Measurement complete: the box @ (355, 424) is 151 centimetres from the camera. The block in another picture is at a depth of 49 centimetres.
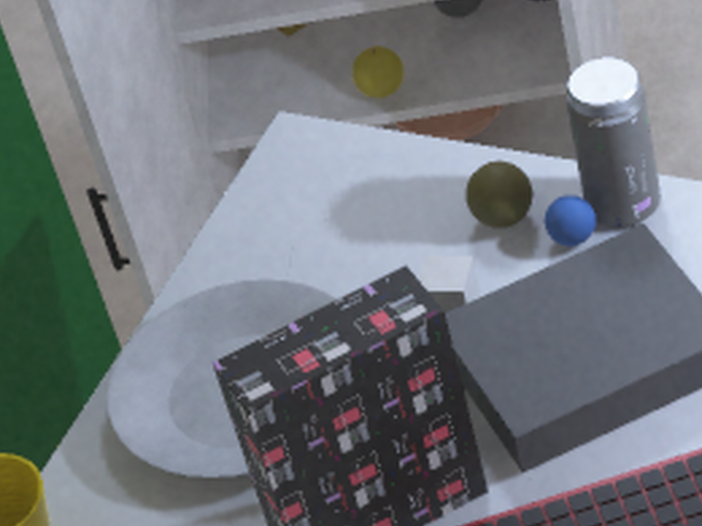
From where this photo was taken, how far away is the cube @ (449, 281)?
~169 centimetres
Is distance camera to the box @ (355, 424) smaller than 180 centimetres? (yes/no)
yes
